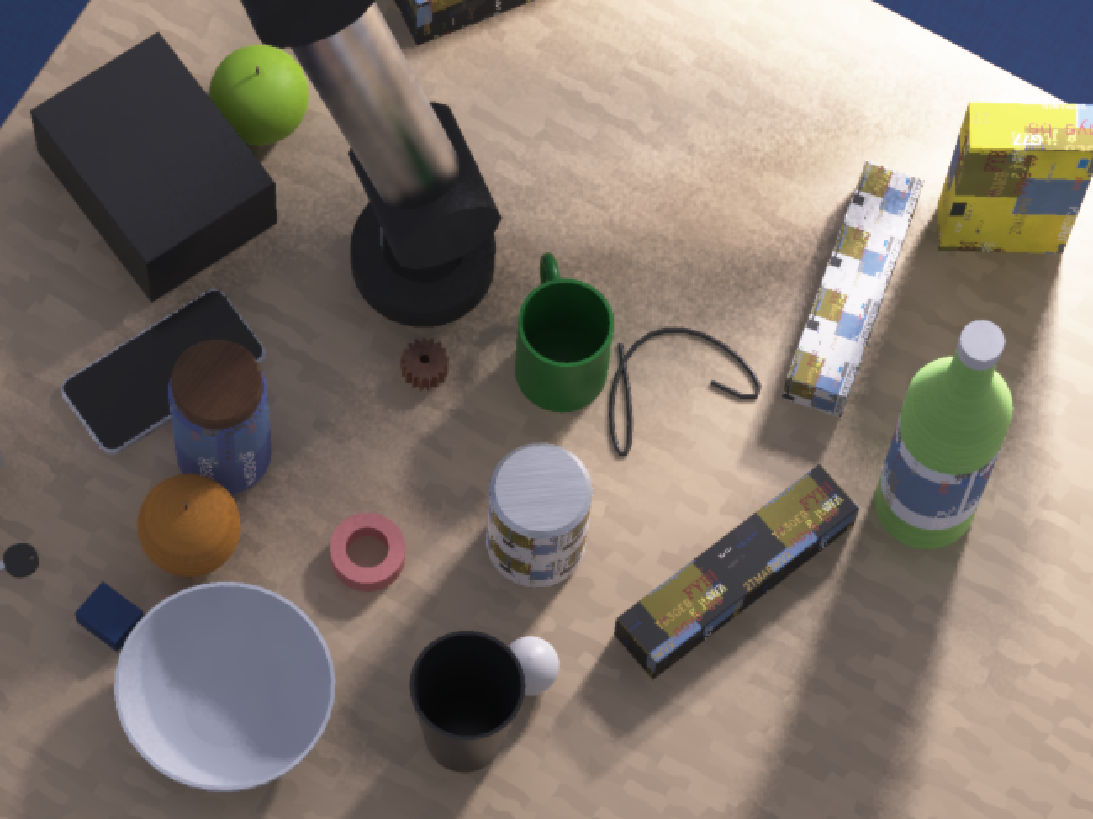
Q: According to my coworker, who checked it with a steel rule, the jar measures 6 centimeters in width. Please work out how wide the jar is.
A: 6 centimeters.
